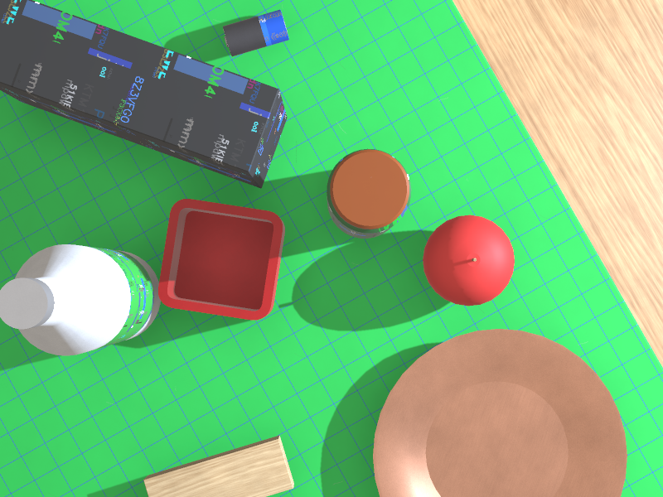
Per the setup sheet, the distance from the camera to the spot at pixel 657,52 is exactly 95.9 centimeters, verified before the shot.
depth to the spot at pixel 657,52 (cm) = 95.9
